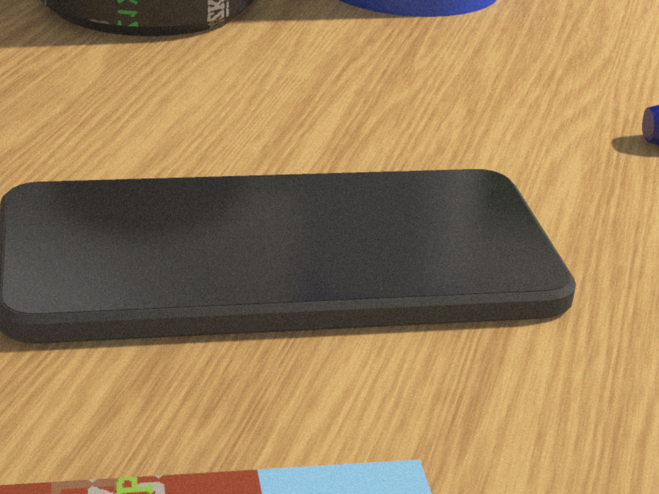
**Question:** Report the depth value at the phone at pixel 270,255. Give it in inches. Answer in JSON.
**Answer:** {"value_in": 13.5}

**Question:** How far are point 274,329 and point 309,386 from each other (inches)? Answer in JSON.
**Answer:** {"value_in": 0.9}

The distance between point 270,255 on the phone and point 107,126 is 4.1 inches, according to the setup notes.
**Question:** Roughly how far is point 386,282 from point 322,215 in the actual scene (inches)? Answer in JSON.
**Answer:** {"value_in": 1.4}

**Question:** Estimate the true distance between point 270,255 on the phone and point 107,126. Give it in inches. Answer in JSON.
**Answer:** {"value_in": 4.1}

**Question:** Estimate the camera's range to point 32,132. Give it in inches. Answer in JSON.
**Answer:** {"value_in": 16.5}

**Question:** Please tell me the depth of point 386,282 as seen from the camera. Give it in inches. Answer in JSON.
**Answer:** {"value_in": 13.3}

